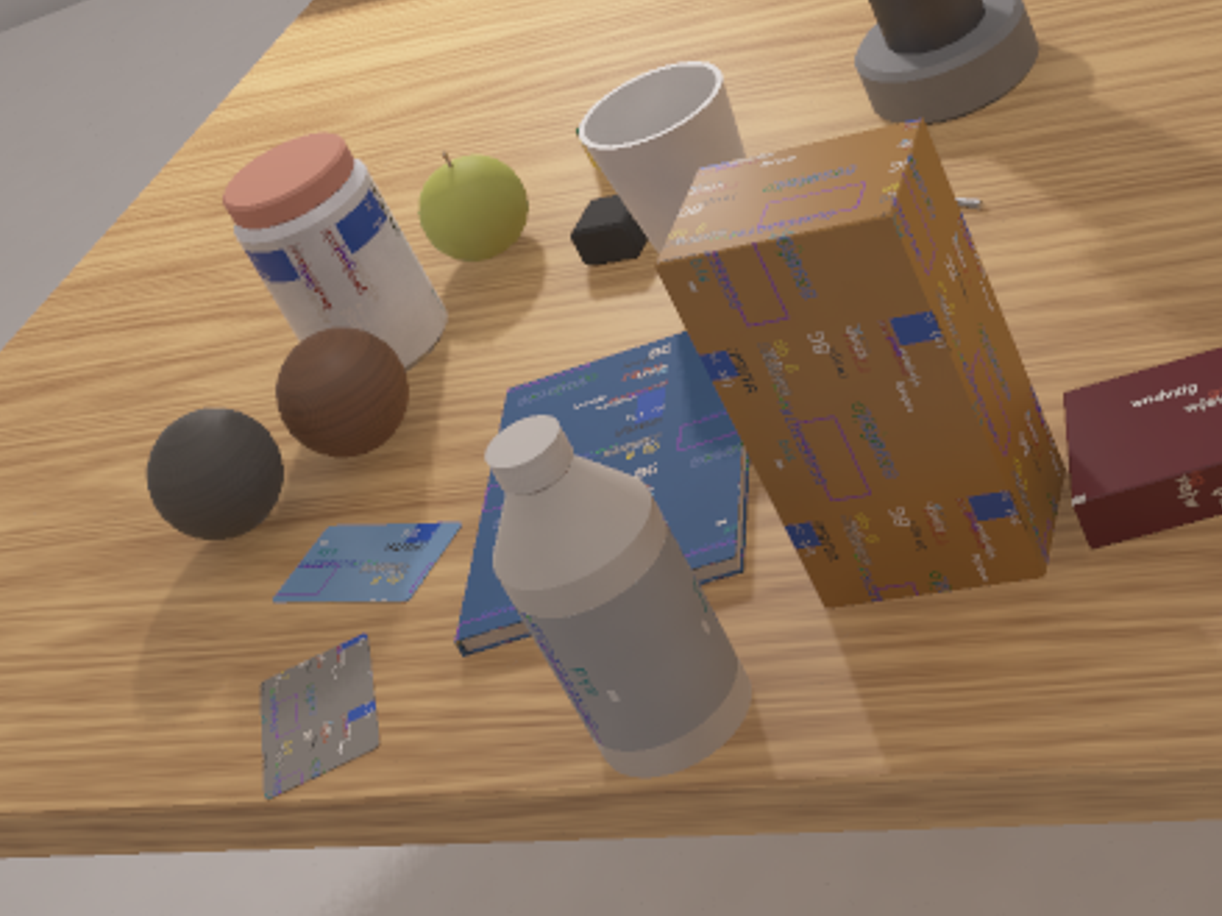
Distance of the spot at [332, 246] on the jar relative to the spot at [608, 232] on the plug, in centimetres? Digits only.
14.7
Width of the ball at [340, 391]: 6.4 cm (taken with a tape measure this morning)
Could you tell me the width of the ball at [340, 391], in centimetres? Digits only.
6.4
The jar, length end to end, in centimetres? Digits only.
11.3
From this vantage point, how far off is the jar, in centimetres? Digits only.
119.2
